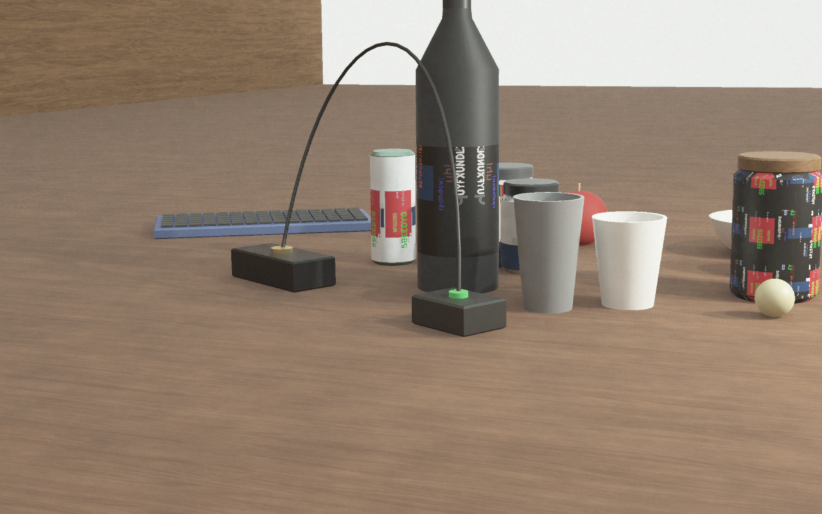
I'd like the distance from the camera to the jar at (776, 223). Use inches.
48.9
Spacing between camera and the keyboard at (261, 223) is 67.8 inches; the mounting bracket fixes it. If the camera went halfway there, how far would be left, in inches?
33.9
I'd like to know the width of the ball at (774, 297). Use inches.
1.4
